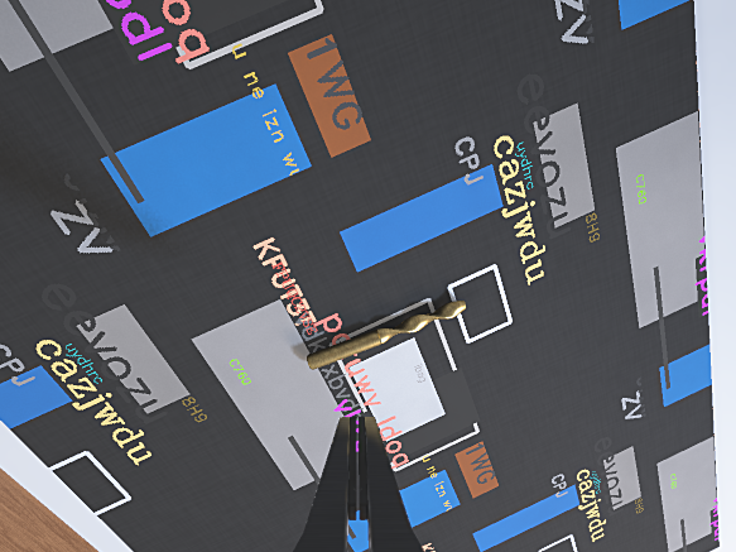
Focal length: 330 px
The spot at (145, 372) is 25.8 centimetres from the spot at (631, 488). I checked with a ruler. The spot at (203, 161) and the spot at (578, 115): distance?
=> Approx. 13.4 centimetres.
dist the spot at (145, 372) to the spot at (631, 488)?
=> 25.8 centimetres.
